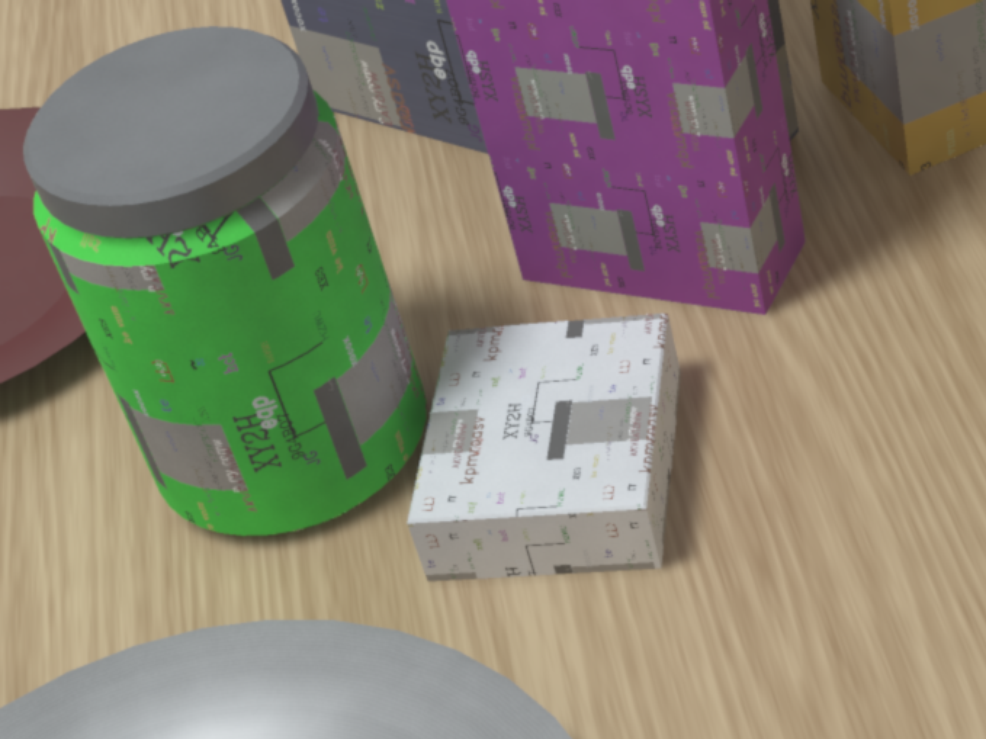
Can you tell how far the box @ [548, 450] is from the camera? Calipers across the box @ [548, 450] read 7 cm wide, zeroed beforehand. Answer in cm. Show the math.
Physical span = 7.0 cm (from the question)
Edge pixels: (422, 454), (673, 440)
Apparent span = sqrt((673 - 422)^2 + (454 - 440)^2) = 251 px
Focal length ≈ 2240 px
Distance = focal length * physical span / apparent span = 2240 * 7.0 / 251 = 62.5 cm
